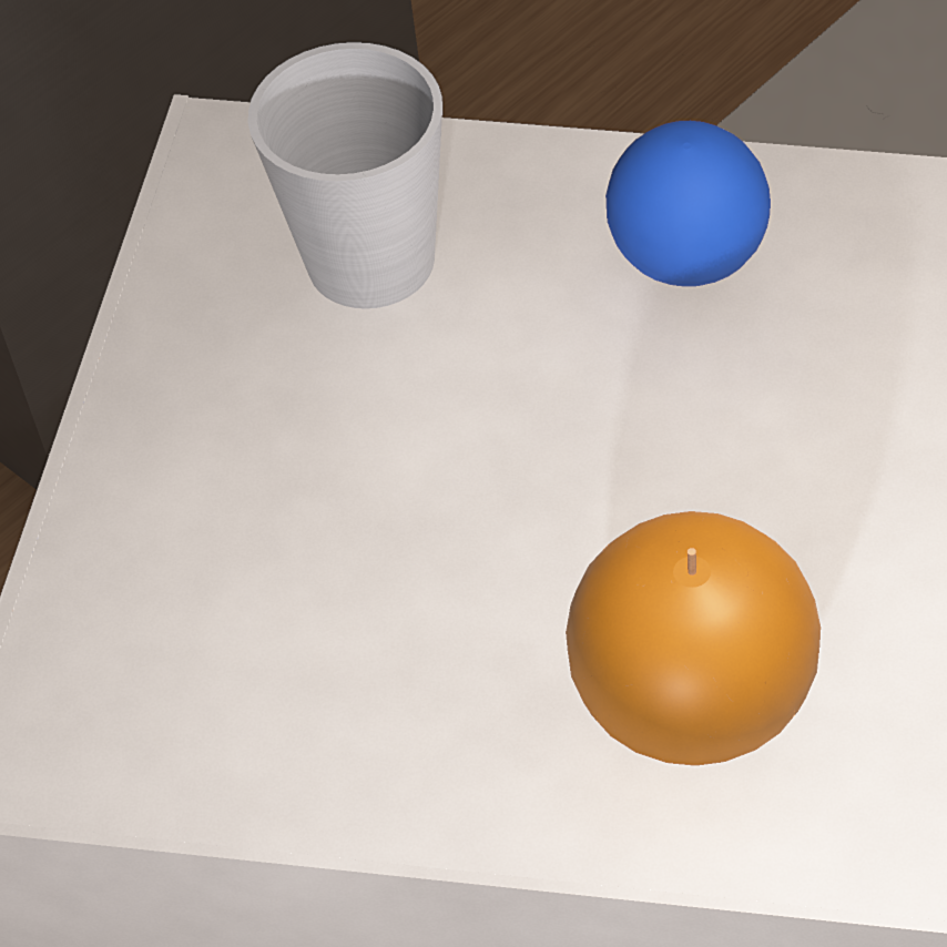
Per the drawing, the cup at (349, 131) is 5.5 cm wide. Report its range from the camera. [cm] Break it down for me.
Real size ≈ 5.5 cm (your figure)
Opposite edges: (267, 175), (438, 175)
Size in pixels = 438 − 267 = 171 px
Focal length ≈ 2490 px
Distance = focal length × real size ÷ size in pixels = 2490 × 5.5 ÷ 171 = 80.1 cm
